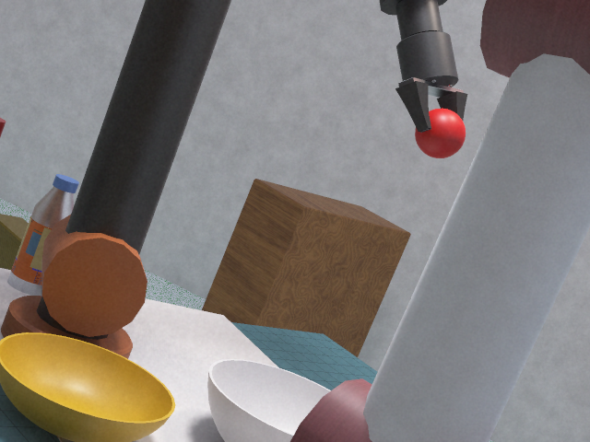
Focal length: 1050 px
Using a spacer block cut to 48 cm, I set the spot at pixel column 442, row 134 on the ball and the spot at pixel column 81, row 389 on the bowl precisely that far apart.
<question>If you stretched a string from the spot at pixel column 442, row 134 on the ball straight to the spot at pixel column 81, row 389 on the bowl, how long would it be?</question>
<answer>From what you told me, 48 cm.</answer>
